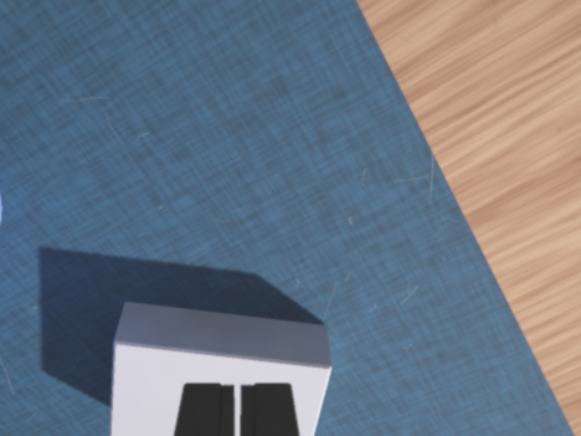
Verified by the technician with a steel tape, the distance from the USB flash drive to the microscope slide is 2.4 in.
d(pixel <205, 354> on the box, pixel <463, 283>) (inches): 3.5
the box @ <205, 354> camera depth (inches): 8.6
